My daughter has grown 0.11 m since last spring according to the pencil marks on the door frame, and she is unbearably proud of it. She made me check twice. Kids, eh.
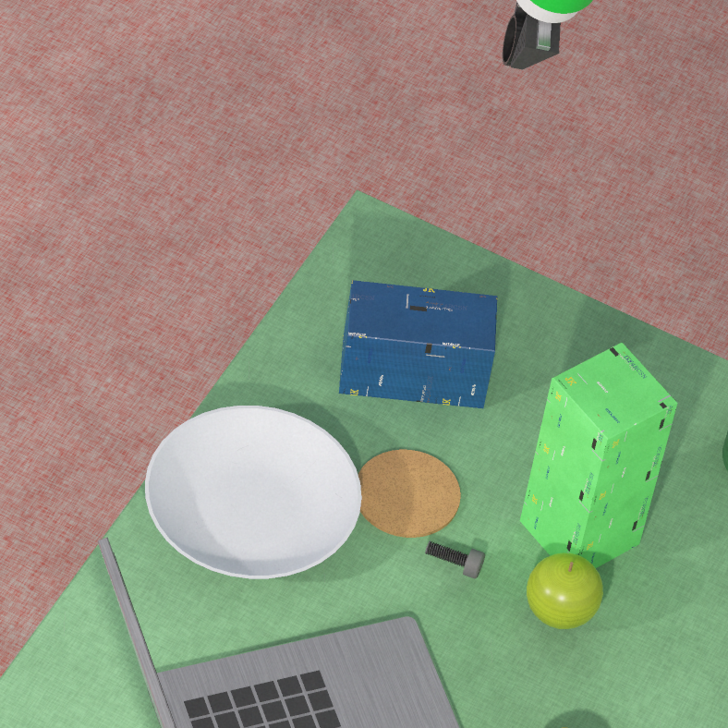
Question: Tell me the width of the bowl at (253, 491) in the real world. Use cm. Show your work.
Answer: Depth ≈ 292.9 cm
Endpoints: (145, 491), (360, 491)
Size in pixels = 360 - 145 = 215 px
Focal length ≈ 3610 px
Physical size = depth · size in pixels / focal length = 292.9 · 215 / 3610 = 17.4 cm
